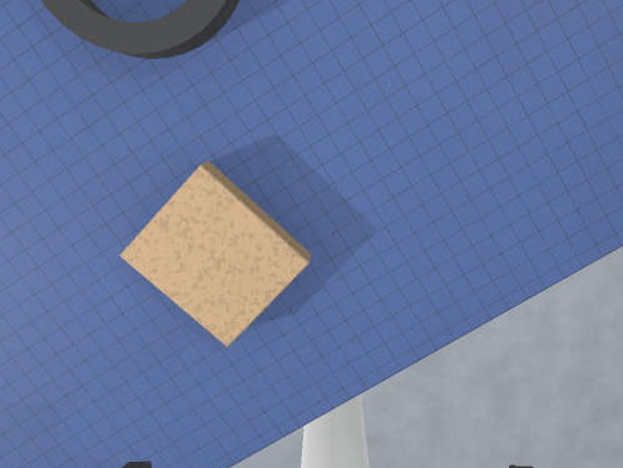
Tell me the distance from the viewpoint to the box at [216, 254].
28.1 cm
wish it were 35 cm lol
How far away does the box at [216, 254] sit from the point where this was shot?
28.1 cm
